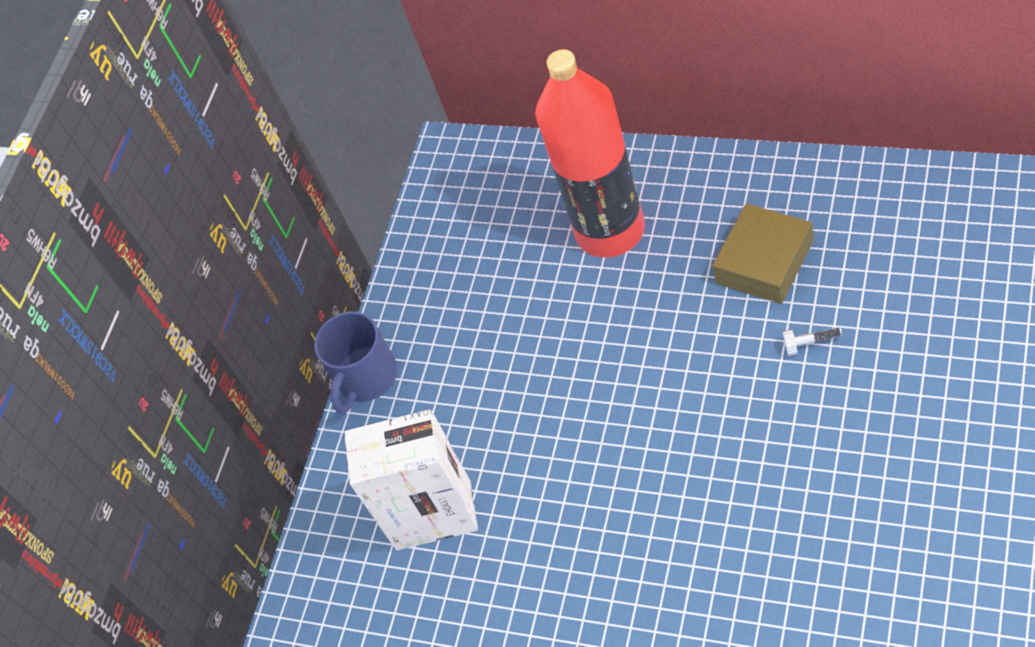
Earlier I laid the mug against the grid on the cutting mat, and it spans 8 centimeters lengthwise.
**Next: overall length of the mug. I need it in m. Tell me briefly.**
0.08 metres, going by the figure you gave.

